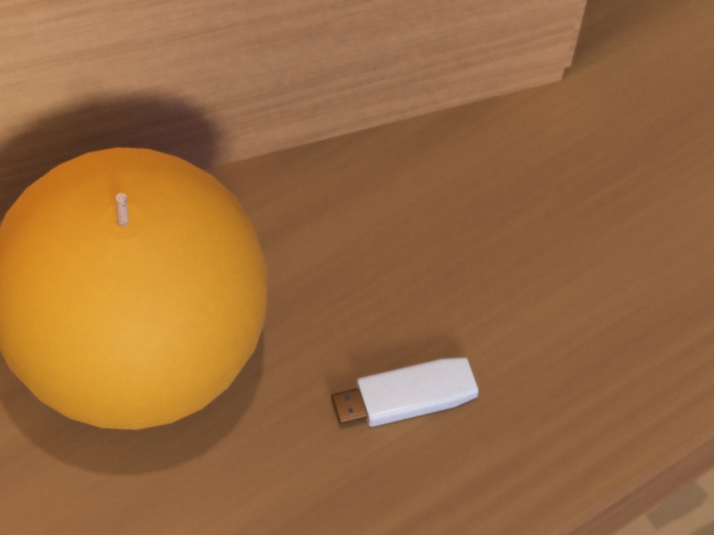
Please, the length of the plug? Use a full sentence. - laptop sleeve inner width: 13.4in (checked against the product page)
The longest visible dimension of the plug is 1.4in.
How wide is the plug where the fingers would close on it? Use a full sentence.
The physical width of the plug comes out to 0.5in.
